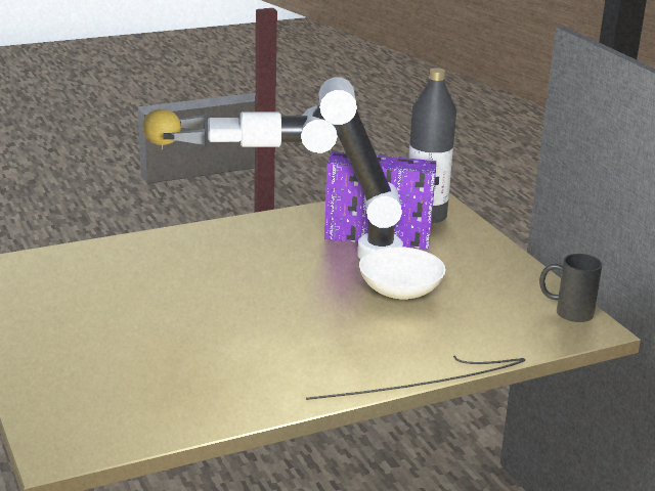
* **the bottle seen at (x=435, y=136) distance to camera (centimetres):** 226
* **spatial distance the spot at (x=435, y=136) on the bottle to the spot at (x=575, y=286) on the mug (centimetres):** 45
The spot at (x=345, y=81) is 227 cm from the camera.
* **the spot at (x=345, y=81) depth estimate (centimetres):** 227
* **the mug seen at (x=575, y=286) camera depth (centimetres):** 218
